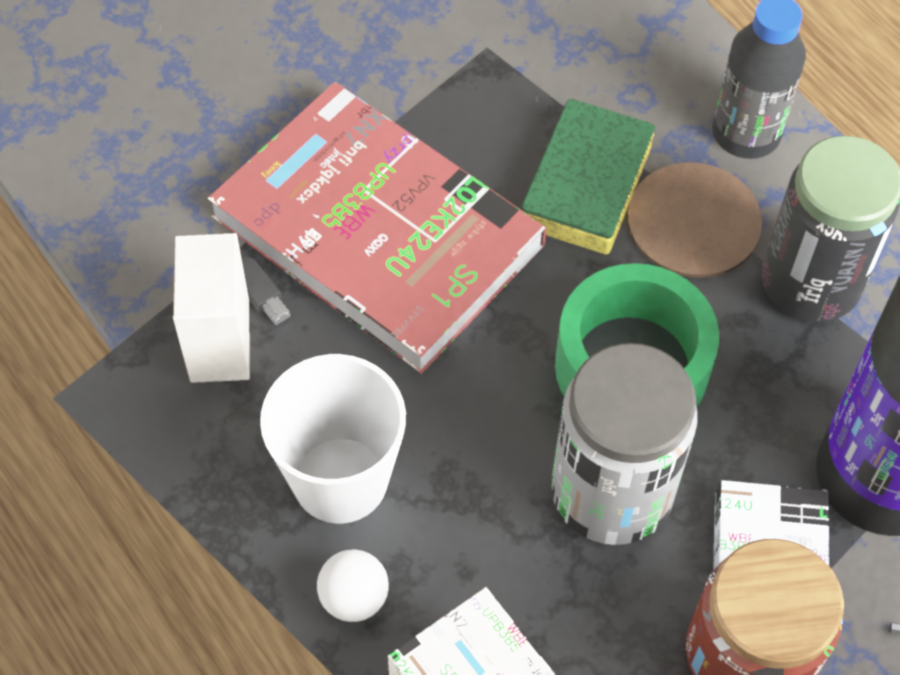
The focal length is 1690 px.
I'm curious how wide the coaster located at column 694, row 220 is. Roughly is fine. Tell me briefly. Something like 0.09 m.
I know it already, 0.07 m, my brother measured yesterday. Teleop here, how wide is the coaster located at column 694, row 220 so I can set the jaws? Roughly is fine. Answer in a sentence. The answer is 0.07 m.
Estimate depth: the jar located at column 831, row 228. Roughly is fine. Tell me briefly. Depth: 0.79 m.
